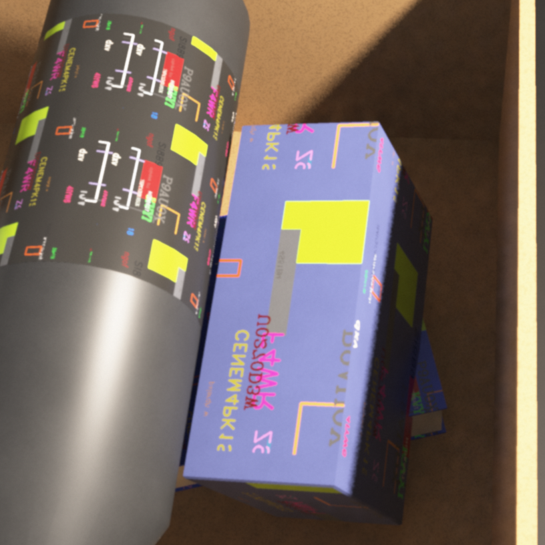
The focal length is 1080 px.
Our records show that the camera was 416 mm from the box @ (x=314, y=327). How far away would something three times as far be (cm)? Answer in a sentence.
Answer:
It works out to 124.8 cm.
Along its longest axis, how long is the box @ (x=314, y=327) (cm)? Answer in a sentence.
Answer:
The true length of the box @ (x=314, y=327), not its pixel size, is 17.2 cm.
